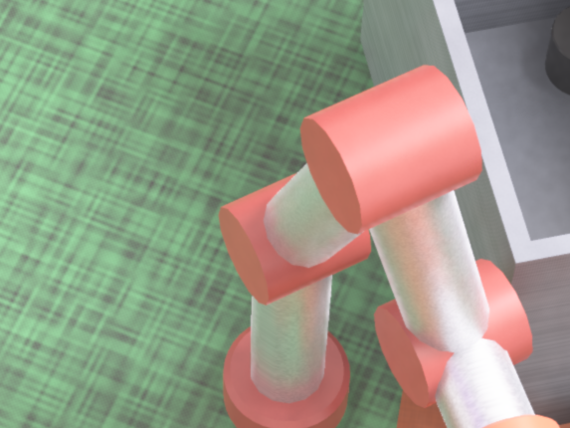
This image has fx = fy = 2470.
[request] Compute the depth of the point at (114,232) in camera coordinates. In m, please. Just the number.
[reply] 1.57
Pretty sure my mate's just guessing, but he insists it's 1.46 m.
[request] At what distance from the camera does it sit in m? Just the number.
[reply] 1.57
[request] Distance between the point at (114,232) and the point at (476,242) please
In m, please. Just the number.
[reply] 0.28
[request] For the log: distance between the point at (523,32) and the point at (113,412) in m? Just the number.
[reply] 0.38
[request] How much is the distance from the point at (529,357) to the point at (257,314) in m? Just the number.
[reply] 0.16
